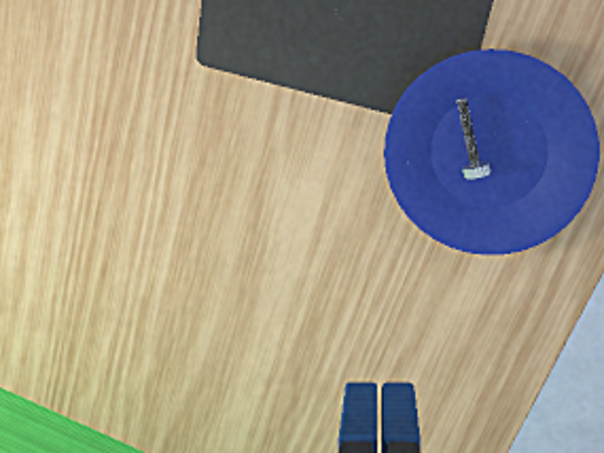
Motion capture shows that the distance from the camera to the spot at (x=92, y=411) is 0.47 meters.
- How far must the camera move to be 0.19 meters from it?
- 0.28 meters
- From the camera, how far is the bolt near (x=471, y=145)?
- around 0.299 meters
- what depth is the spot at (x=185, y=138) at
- around 0.367 meters
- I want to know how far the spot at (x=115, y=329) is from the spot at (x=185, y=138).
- around 0.151 meters
